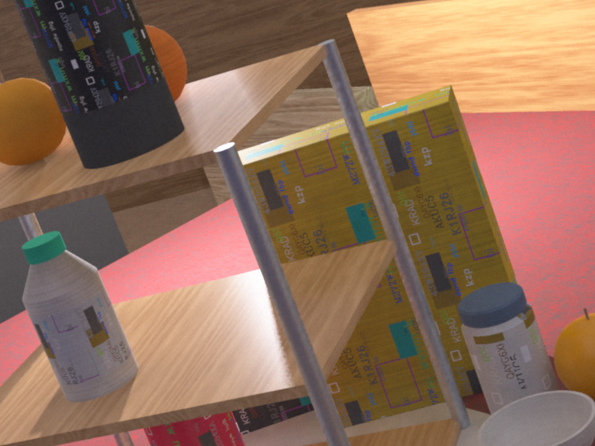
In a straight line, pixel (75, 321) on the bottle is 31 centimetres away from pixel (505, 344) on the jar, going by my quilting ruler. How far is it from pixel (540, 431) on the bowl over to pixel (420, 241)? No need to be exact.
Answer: Approximately 17 centimetres.
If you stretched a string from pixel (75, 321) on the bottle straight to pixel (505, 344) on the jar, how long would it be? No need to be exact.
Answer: 31 centimetres.
